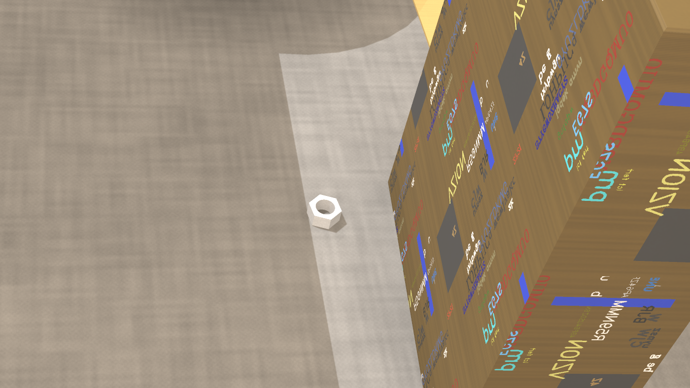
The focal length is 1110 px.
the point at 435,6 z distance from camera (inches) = 23.7
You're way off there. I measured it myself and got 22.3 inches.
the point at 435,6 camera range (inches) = 22.3
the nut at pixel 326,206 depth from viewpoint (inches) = 18.2
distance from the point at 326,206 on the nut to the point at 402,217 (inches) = 1.3
